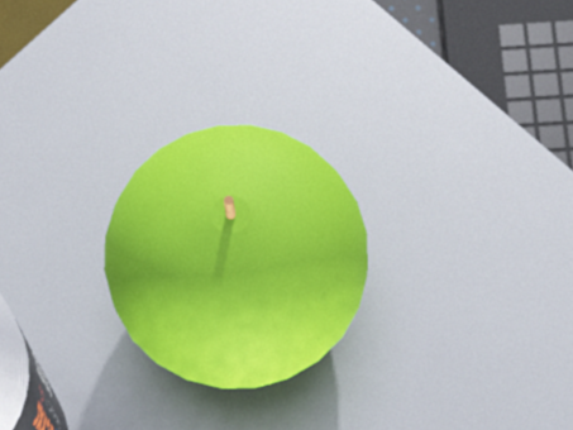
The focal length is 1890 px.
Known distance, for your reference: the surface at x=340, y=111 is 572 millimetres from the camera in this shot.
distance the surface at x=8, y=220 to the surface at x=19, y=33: 1471 millimetres
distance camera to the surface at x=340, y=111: 572 millimetres
